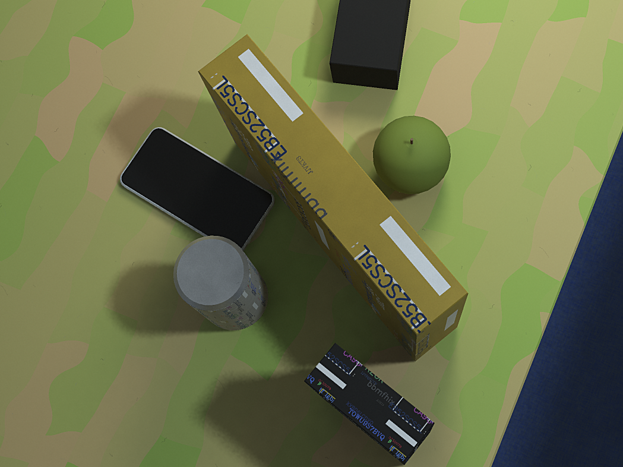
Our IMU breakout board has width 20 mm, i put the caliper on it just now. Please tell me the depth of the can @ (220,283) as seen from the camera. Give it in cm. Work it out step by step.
Physical size ≈ 6.3 cm
Endpoints: (191, 306), (251, 261)
Size in pixels = √((251 − 191)² + (306 − 261)²) = 75 px
Focal length ≈ 960 px
Distance = focal length × physical size ÷ size in pixels = 960 × 6.3 ÷ 75 = 80.6 cm
